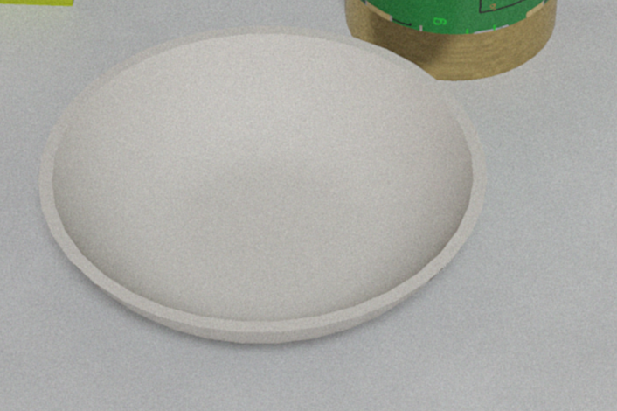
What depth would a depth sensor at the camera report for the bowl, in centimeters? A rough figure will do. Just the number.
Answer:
56
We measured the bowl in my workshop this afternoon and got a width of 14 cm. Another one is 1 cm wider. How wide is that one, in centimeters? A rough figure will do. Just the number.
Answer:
15
